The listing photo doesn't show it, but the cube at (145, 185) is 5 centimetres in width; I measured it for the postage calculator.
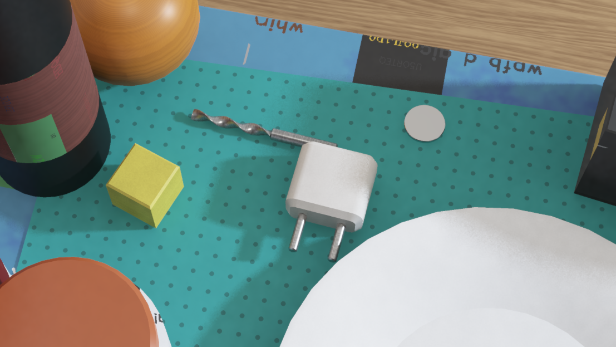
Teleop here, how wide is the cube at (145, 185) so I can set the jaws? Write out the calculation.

True size = 5.0 cm (your figure)
Answer: 5.0 cm
